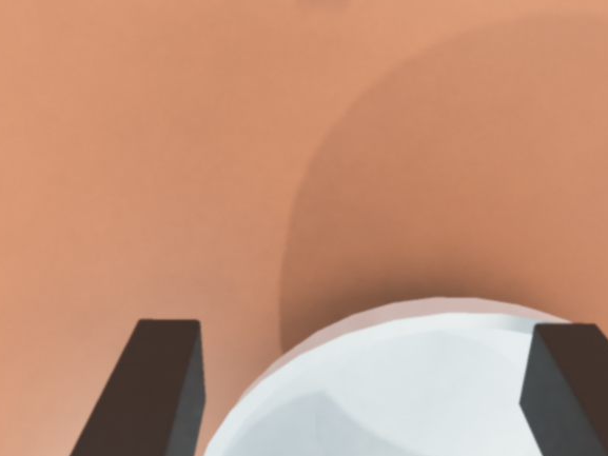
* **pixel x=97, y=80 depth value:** 12 centimeters
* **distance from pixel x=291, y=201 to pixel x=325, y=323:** 3 centimeters
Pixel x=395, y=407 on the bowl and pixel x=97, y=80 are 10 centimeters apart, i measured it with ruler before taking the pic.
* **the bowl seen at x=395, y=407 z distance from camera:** 15 centimeters
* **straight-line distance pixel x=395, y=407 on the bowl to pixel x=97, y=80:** 10 centimeters
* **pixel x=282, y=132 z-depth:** 13 centimeters
